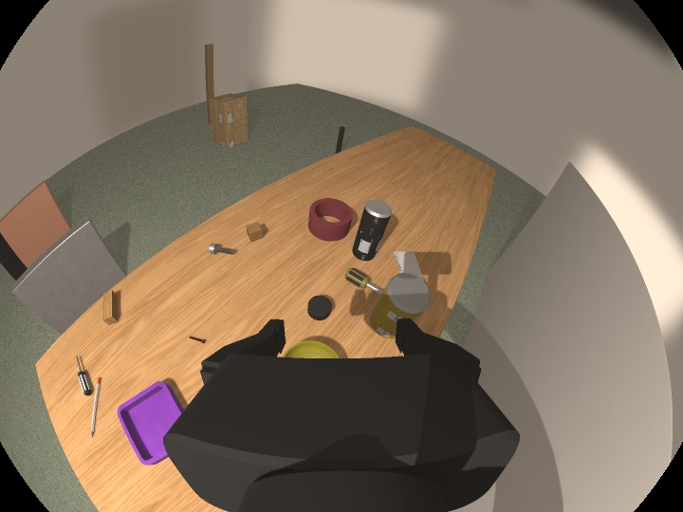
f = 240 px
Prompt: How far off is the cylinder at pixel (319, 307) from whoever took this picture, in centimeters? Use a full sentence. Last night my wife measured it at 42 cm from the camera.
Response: The cylinder at pixel (319, 307) is at a depth of 42 centimetres.

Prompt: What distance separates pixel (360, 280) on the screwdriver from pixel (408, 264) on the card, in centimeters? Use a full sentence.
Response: The 3D distance between pixel (360, 280) on the screwdriver and pixel (408, 264) on the card comes to 14.6 centimetres.

